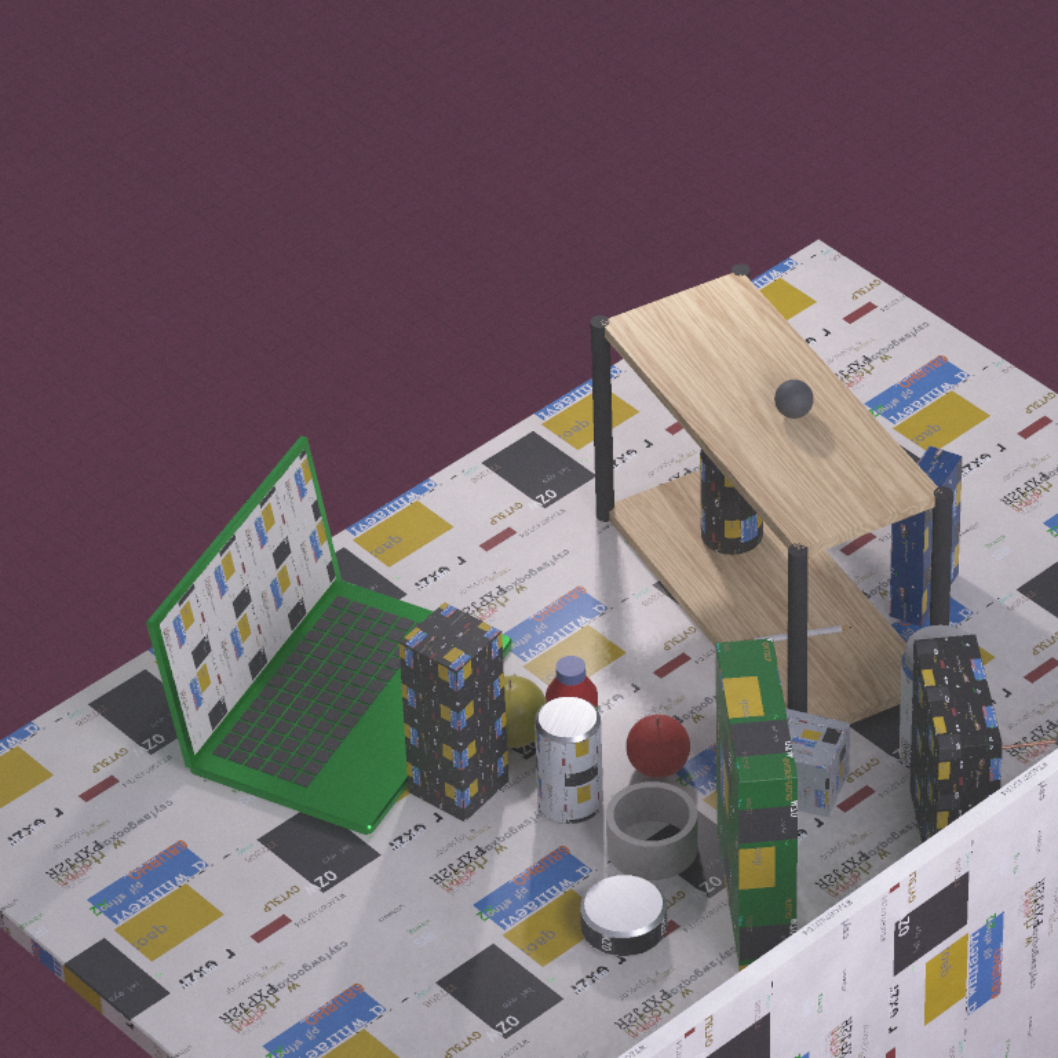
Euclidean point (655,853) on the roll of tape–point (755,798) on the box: 0.26 m
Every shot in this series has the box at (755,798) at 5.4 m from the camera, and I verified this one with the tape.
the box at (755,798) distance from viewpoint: 5.4 m
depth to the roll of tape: 5.64 m
